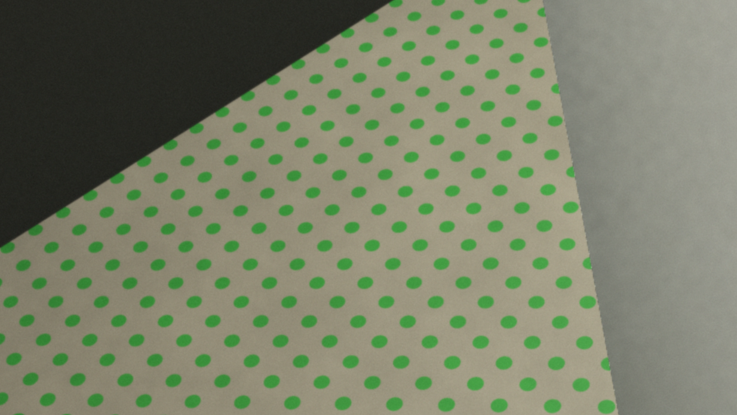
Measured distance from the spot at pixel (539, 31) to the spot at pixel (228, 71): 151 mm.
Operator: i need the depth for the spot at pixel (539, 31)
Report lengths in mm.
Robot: 890 mm.
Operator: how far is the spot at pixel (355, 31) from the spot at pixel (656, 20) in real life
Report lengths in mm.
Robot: 700 mm.
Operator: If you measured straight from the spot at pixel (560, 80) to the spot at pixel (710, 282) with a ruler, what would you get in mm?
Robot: 34 mm.
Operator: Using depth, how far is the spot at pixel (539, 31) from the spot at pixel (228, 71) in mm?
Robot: 151 mm.
